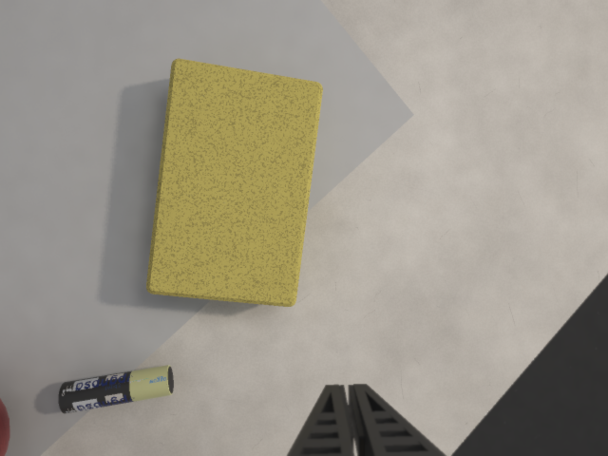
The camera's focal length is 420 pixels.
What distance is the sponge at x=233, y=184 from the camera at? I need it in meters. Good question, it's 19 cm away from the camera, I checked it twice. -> 0.19 meters
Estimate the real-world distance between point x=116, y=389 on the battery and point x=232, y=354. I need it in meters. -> 0.057 meters
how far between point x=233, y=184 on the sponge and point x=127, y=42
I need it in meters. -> 0.091 meters
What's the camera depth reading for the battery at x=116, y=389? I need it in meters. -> 0.198 meters
